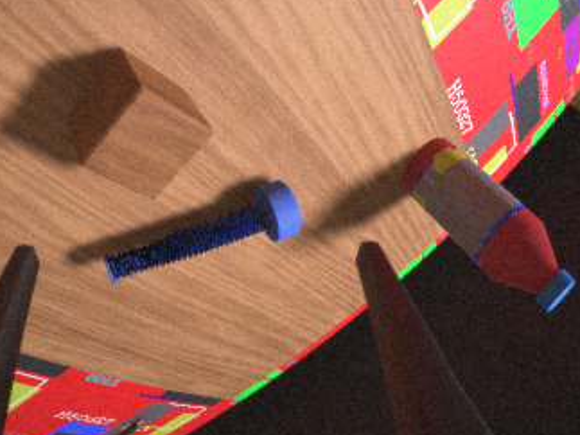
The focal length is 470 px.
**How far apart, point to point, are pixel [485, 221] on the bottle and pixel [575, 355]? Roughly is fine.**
Approx. 31 cm

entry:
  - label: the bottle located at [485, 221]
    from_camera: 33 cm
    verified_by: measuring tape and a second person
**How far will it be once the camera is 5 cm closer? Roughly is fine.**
28 cm

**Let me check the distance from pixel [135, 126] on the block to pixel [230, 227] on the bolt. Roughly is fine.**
Approx. 12 cm

